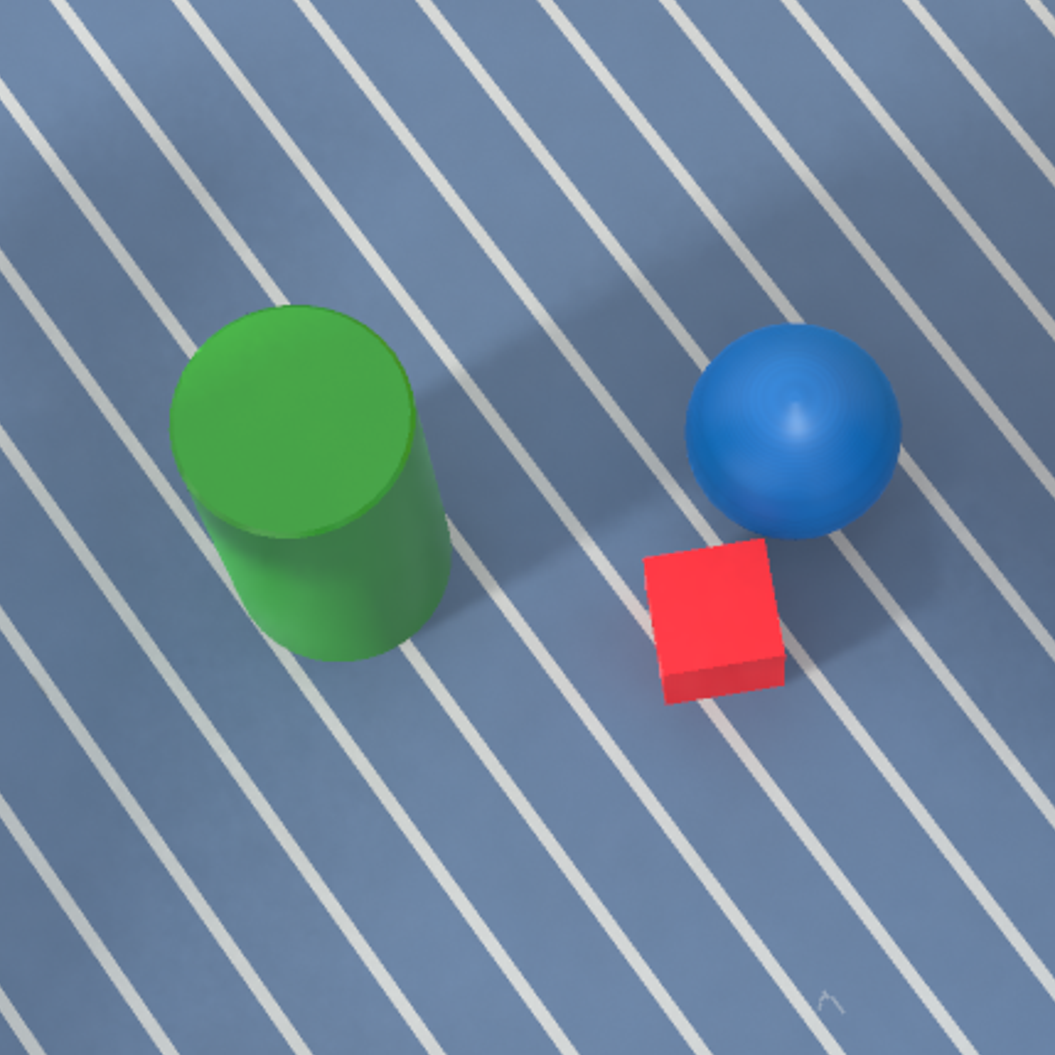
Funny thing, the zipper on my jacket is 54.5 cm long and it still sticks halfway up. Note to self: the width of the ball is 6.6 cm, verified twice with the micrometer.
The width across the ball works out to 6.6 cm.
